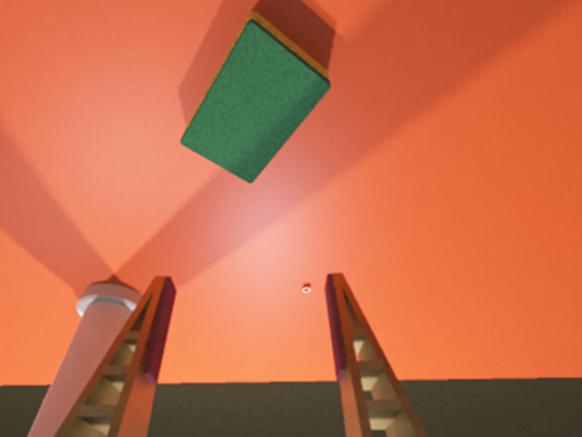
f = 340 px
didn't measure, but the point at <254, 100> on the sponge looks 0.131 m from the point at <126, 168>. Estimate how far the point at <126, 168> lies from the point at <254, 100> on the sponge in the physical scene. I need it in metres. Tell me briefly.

That's roughly 0.147 m.

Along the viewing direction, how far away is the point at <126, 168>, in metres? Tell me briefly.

I'd estimate 0.312 m.

